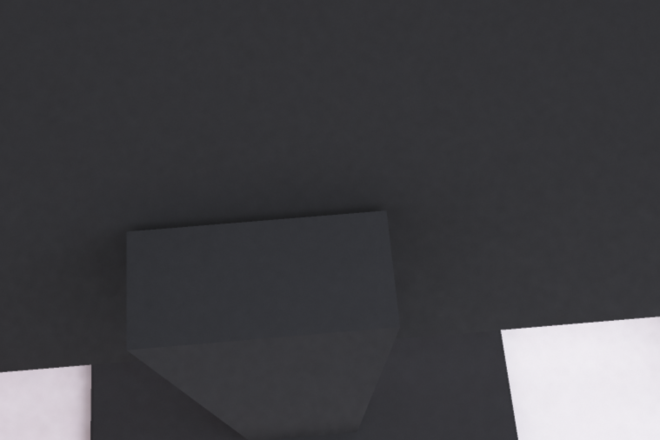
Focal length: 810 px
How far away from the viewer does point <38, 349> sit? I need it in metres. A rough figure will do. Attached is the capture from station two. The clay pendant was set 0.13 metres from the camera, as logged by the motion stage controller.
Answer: 0.28 metres
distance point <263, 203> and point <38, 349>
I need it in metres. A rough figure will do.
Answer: 0.16 metres
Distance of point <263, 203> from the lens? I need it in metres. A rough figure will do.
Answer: 0.17 metres
